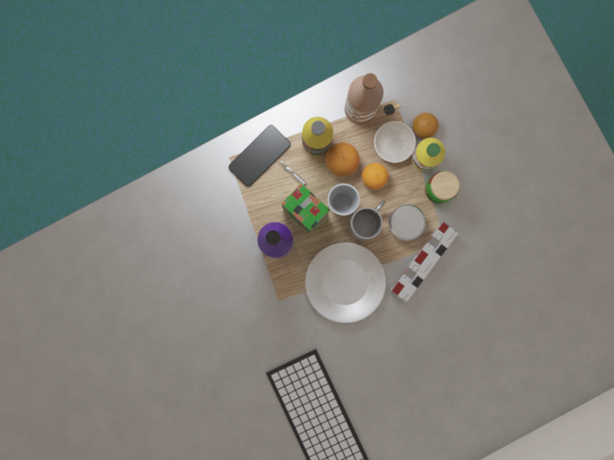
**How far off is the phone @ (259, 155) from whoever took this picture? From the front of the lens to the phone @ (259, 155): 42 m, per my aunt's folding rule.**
42 m can't be right. It looks like about 2 m.

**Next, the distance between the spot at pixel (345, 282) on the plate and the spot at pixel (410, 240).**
0.18 m

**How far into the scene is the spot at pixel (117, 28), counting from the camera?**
2.81 m

